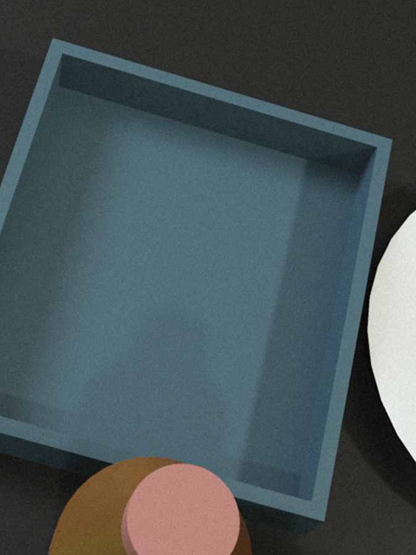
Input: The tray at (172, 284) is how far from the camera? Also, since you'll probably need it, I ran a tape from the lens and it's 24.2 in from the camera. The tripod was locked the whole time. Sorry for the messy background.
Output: 24.2 in
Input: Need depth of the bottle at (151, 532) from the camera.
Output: About 13.4 in
